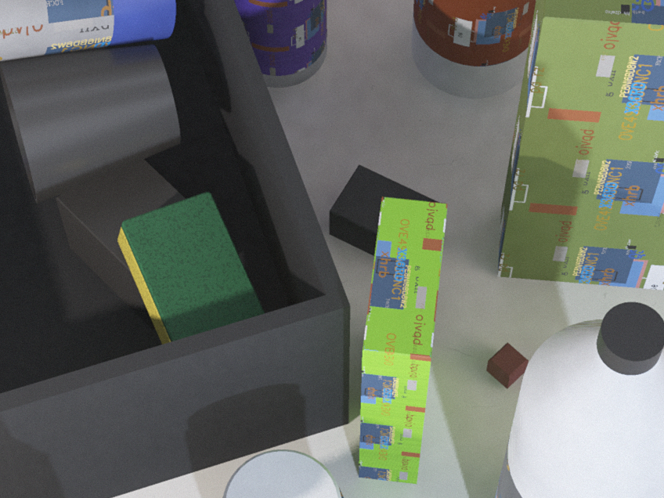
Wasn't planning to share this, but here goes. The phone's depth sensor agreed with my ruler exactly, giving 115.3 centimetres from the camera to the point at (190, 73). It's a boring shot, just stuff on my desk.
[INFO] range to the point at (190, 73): 115.3 centimetres
